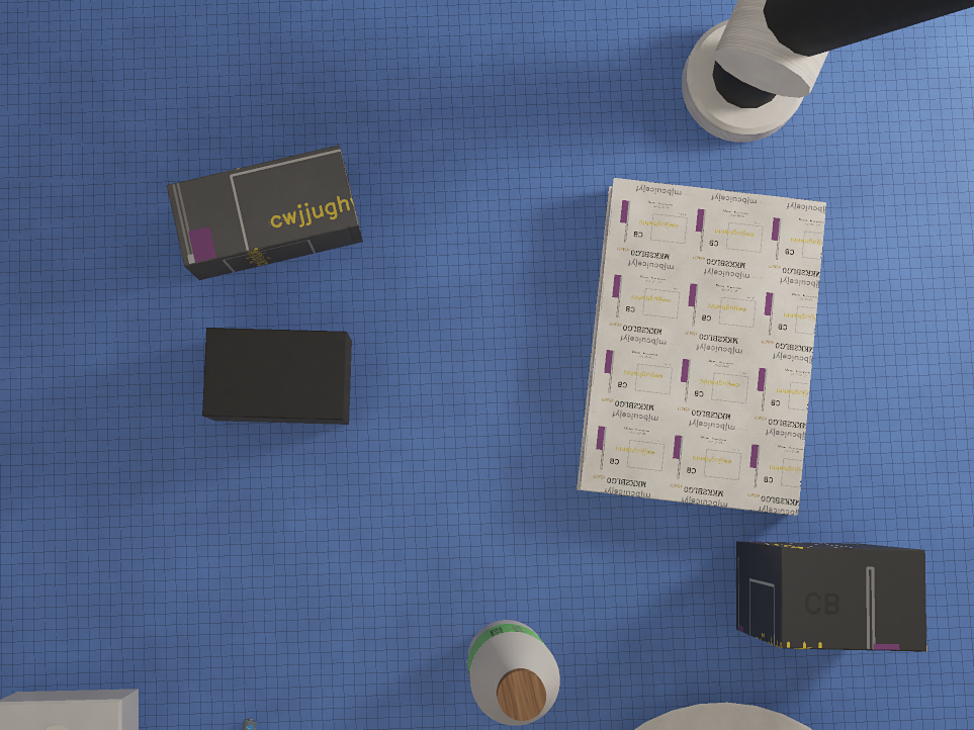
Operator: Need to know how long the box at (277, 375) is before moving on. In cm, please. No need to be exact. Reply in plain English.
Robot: Approximately 11 centimeters.
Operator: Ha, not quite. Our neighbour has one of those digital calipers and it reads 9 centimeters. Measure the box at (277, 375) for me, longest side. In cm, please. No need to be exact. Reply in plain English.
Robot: 9 centimeters end to end.
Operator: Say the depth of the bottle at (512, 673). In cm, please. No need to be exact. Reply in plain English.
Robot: 86 centimeters from the camera.
